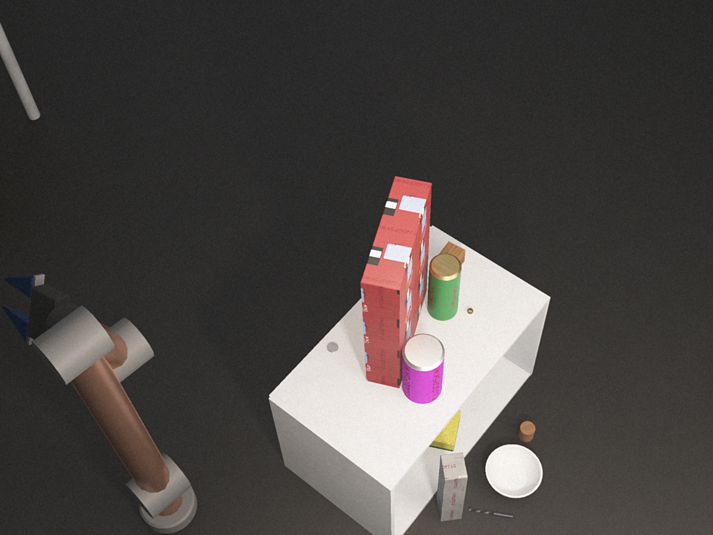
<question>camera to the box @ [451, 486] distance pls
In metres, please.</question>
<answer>about 1.6m</answer>
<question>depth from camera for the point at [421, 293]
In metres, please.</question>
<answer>about 1.6m</answer>
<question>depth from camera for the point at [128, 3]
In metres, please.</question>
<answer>about 2.6m</answer>
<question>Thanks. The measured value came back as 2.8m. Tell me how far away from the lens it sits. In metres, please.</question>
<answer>2.8m</answer>
